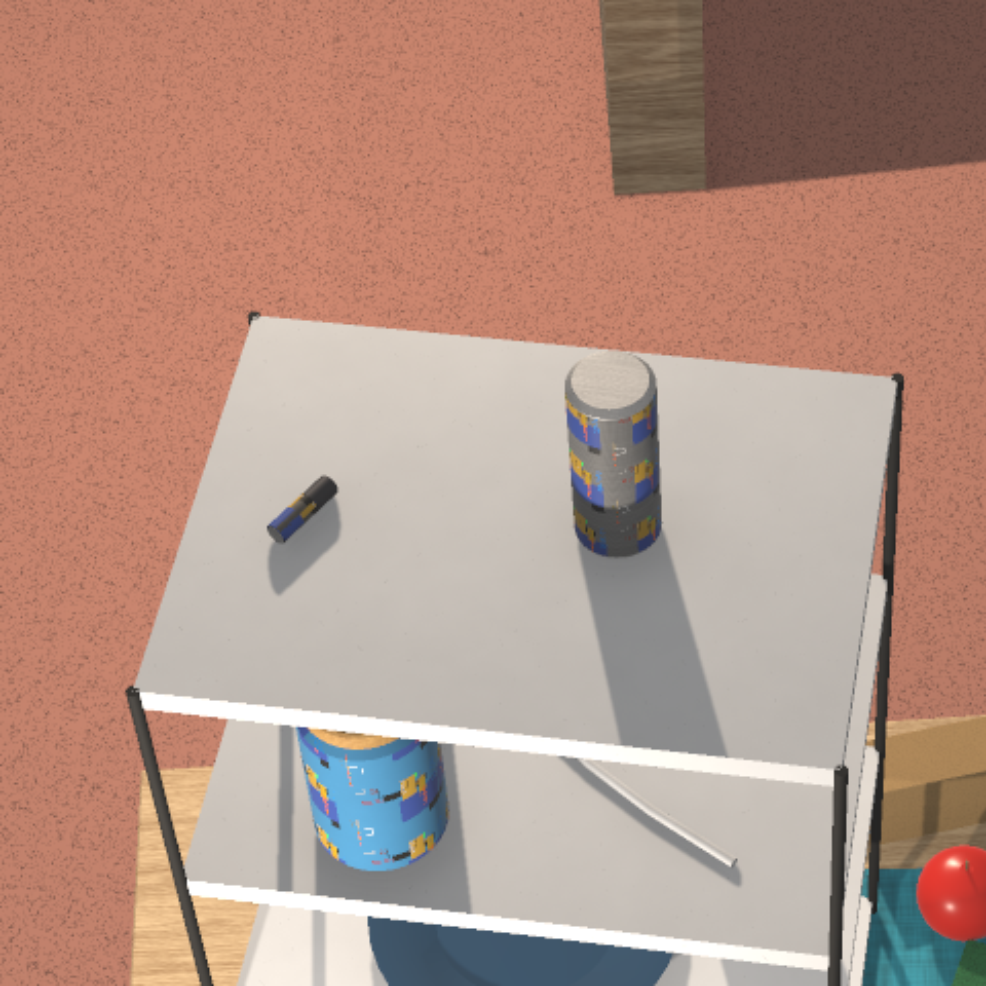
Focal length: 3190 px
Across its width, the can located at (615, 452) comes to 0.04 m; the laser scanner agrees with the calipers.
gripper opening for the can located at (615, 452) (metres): 0.04
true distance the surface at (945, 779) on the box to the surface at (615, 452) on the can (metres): 0.56
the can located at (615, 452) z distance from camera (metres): 1.43
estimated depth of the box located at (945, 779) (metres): 1.92
